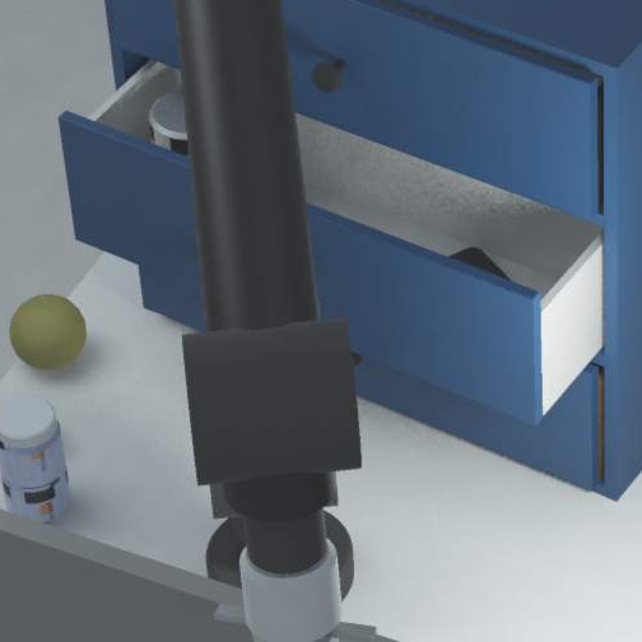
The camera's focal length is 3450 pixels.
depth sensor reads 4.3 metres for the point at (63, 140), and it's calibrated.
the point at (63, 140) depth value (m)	4.3
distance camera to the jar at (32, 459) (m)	4.3
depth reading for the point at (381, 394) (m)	4.5
